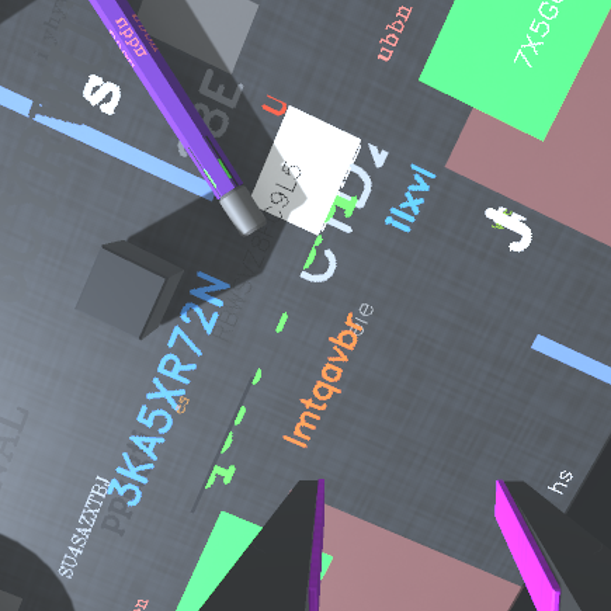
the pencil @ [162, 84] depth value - 20.5 cm.
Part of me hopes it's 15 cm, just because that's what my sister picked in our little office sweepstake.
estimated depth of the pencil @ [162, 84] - 20.5 cm.
